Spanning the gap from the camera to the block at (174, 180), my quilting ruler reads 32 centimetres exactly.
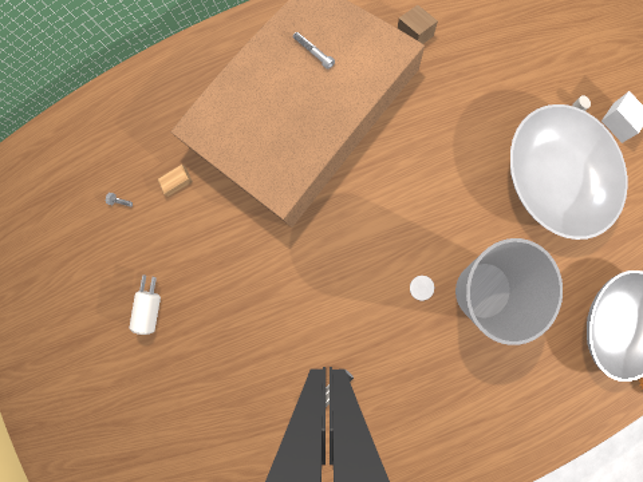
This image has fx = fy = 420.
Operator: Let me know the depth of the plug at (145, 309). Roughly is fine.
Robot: Approx. 30 centimetres
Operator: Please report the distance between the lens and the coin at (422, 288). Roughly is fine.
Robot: Approx. 30 centimetres
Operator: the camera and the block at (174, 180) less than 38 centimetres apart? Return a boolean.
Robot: True
